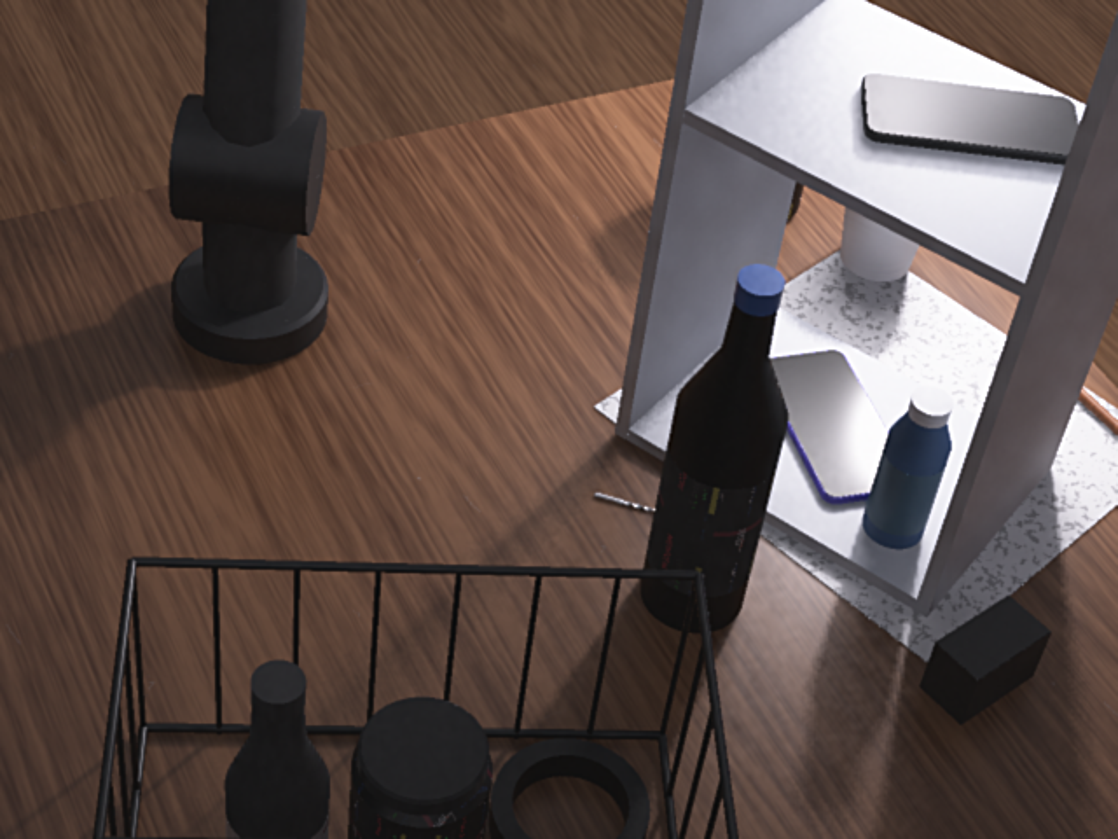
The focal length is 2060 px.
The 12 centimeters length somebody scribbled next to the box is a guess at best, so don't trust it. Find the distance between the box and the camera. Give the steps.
True size ≈ 9.1 cm
Edges: (930, 695), (1039, 622)
Apparent size = √((1039 - 930)² + (695 - 622)²) = 131 px
Depth = focal length × true size / apparent size = 2060 × 9.1 / 131 = 143.1 cm
